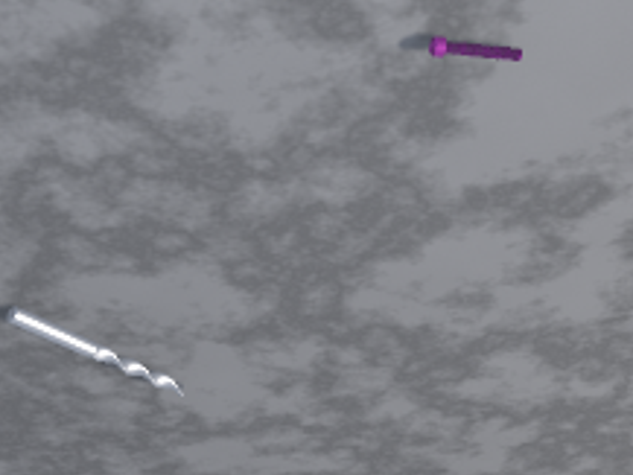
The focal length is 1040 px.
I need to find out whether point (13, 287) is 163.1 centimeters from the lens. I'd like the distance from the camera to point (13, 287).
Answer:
29.2 centimeters
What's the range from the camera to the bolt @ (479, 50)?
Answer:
22.5 centimeters
